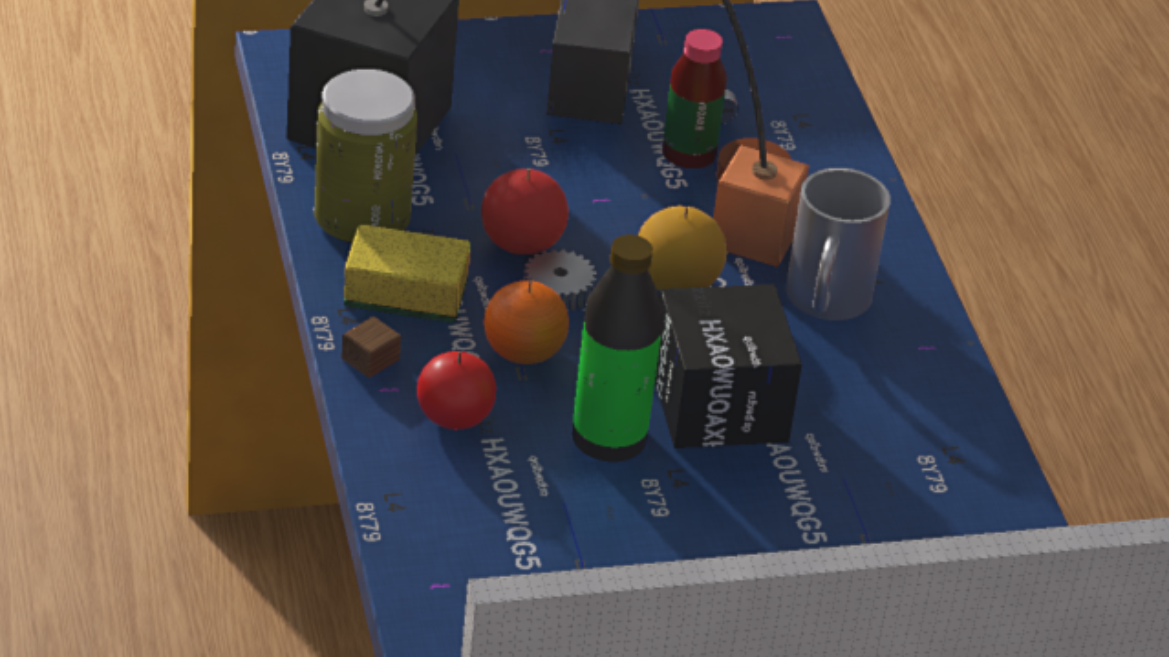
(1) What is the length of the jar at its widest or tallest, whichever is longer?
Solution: 0.4 ft
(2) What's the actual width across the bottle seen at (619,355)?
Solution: 0.2 ft
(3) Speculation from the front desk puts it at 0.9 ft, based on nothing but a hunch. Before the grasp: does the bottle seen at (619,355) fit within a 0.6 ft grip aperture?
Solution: Yes
